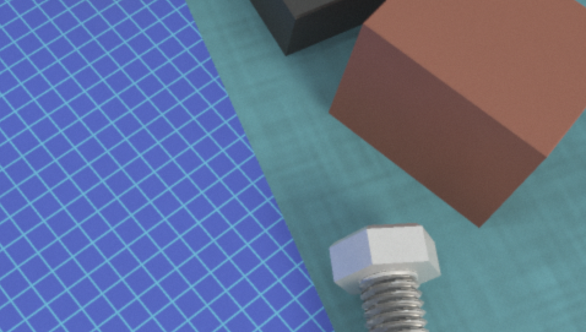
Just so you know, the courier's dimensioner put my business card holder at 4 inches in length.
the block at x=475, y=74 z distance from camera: 11 inches
